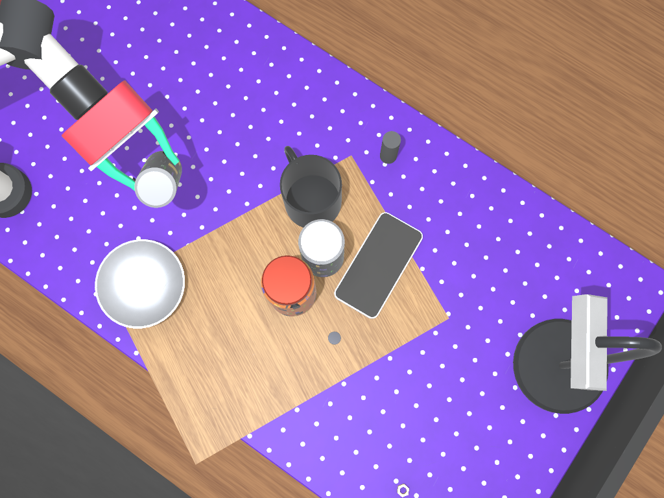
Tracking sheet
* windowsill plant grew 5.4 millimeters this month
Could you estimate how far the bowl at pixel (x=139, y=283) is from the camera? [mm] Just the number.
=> 1129
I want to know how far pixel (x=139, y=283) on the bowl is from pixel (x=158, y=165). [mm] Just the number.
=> 264
